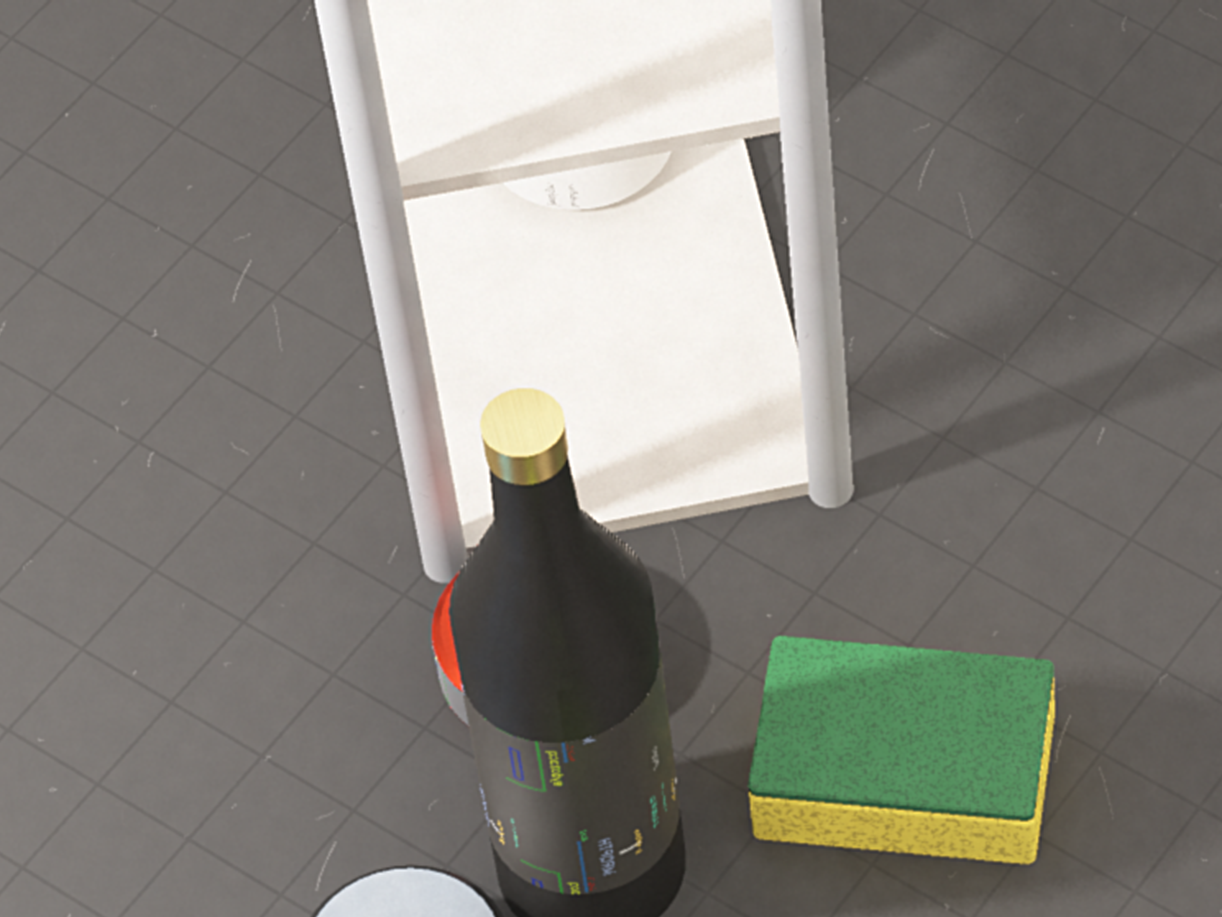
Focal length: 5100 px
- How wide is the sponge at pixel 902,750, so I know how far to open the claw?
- 0.08 m
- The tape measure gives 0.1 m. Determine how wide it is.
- 0.1 m
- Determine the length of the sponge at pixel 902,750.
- 0.14 m
